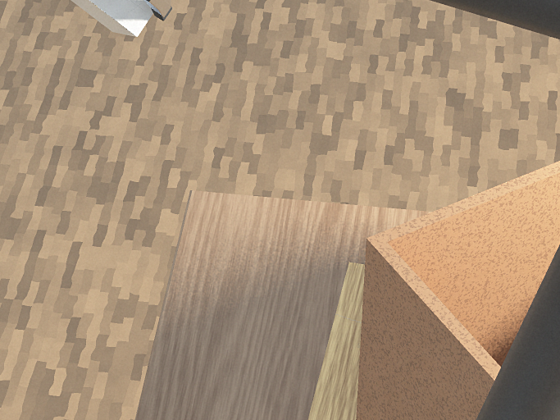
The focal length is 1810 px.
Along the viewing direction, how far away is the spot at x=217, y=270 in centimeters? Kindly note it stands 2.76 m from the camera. 276 centimetres
